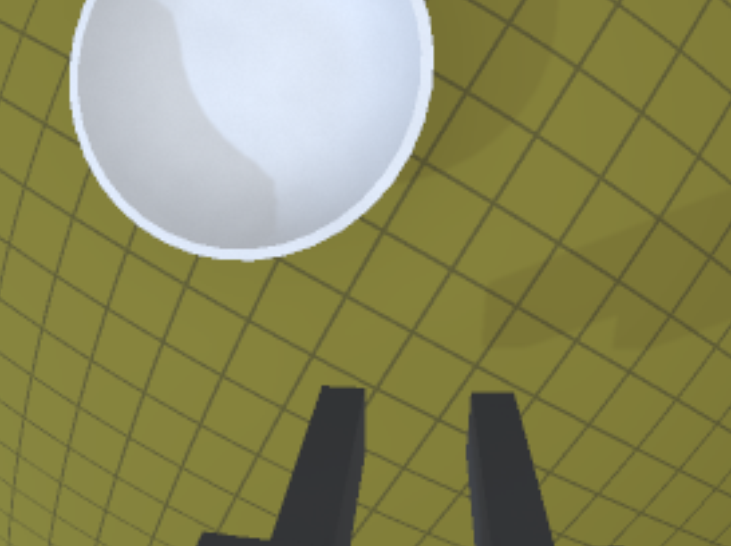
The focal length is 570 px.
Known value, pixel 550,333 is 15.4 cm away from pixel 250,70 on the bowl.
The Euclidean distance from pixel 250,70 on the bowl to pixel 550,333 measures 15.4 cm.
